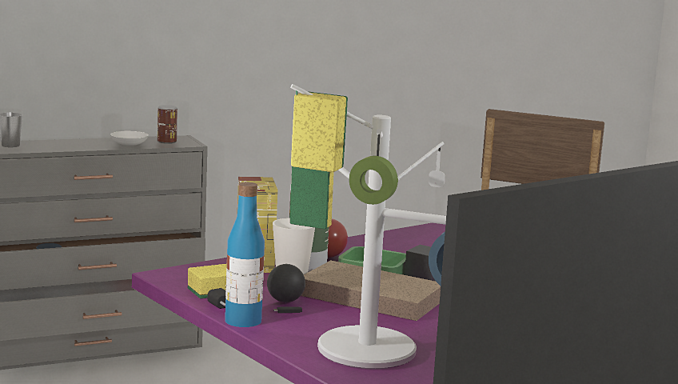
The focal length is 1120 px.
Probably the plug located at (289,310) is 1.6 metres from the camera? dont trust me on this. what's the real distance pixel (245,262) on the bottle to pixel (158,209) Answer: 2.01 metres
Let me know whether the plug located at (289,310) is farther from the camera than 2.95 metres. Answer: no
